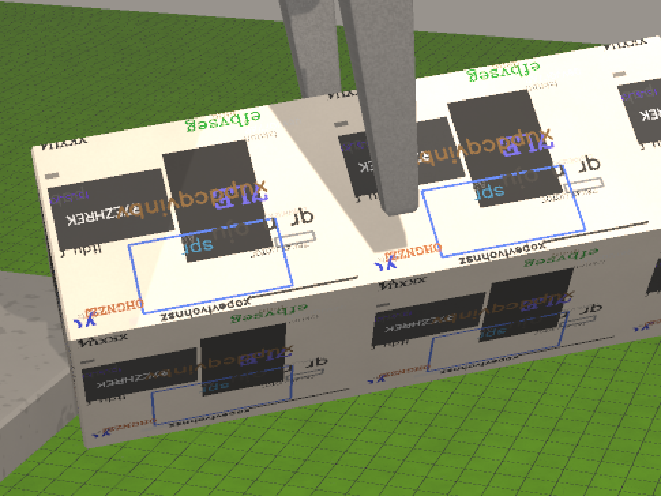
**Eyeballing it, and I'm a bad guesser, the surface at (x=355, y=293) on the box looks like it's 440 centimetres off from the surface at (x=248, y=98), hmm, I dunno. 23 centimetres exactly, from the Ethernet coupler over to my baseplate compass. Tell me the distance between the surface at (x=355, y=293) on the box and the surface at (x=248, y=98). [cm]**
407.4 cm

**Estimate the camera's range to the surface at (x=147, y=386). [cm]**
62.4 cm

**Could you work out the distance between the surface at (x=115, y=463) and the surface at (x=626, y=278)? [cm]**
214.6 cm

